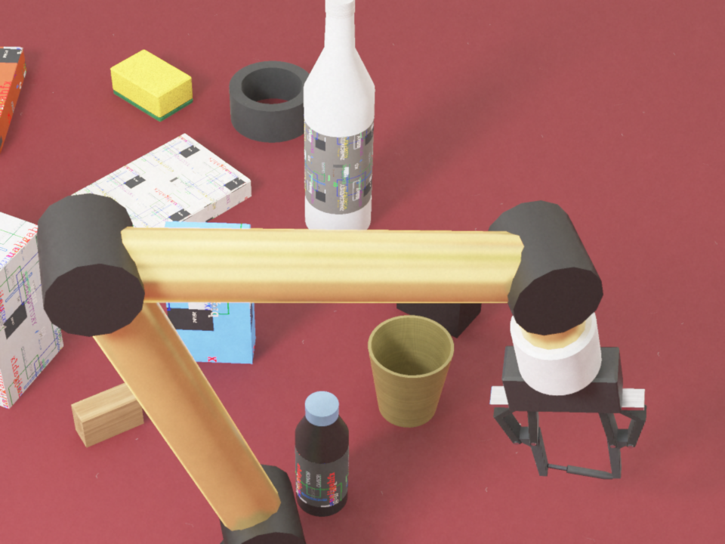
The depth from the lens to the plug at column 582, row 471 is 129 centimetres.
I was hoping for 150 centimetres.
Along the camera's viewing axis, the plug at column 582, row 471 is 129 centimetres out.
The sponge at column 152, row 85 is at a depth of 178 centimetres.
